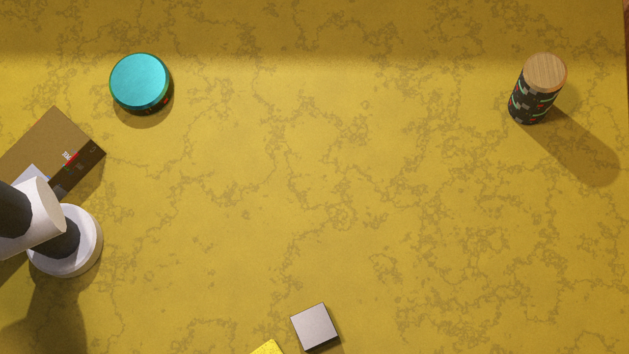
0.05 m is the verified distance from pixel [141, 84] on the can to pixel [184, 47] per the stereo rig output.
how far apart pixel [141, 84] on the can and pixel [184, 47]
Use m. 0.05 metres
